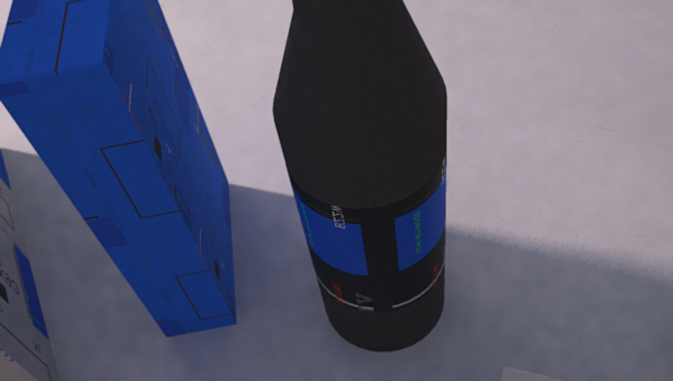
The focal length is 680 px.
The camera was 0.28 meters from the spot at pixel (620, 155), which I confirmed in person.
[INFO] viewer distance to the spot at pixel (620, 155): 0.28 meters.
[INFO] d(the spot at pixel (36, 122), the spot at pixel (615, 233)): 0.204 meters.
